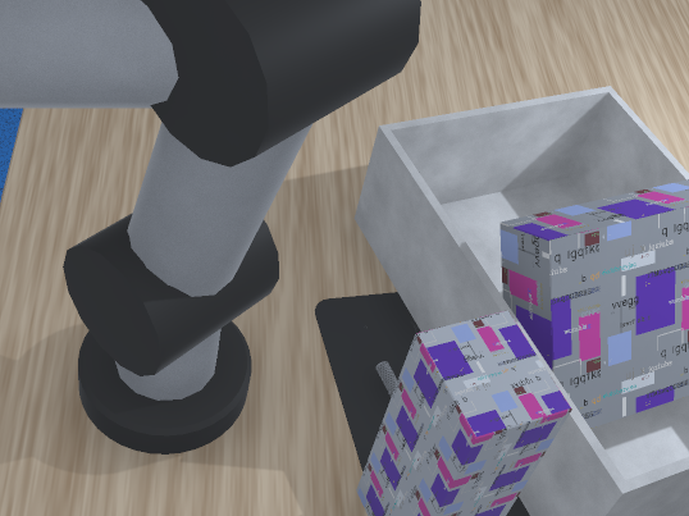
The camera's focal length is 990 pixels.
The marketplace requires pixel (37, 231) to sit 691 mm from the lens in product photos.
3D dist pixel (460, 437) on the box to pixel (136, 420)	267 mm.
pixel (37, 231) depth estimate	891 mm.
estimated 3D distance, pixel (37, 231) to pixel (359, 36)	507 mm.
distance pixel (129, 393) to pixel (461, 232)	380 mm.
